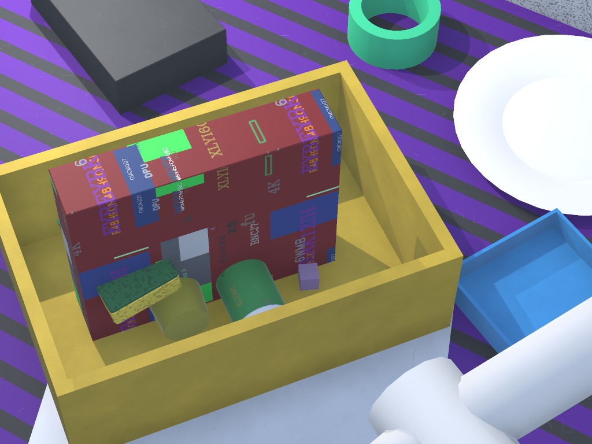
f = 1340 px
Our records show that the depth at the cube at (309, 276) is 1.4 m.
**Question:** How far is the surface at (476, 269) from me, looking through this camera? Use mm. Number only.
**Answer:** 1432

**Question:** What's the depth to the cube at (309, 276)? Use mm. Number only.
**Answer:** 1400

